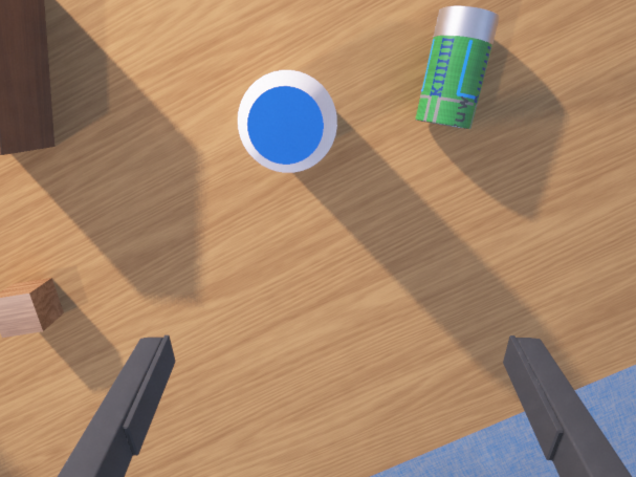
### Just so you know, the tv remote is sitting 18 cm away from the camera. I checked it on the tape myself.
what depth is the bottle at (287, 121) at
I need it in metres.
Approx. 0.177 m

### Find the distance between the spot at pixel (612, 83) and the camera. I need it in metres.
Approx. 0.284 m

